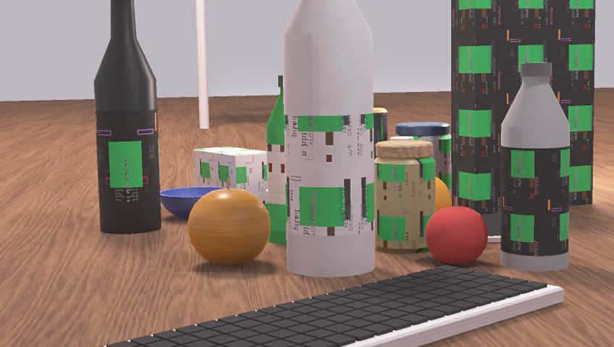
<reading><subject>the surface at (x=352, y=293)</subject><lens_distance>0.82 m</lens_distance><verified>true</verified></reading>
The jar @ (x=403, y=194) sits 1.055 m from the camera.
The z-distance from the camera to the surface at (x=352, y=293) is 0.82 m.
